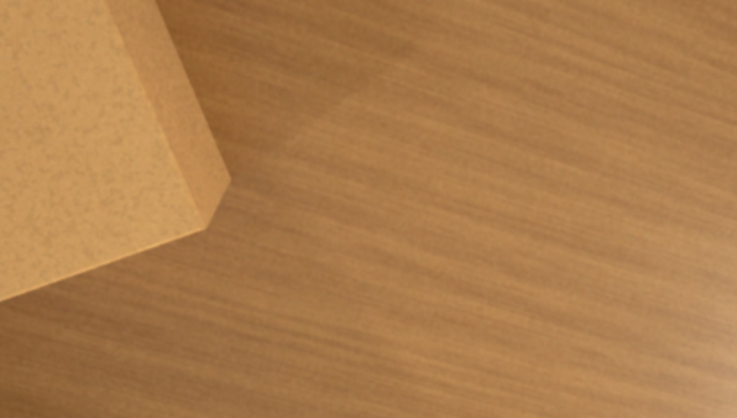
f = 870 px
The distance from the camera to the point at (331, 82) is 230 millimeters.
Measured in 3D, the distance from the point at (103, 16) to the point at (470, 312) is 127 millimeters.
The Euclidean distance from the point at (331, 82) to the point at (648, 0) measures 87 millimeters.
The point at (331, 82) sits 230 millimeters from the camera.
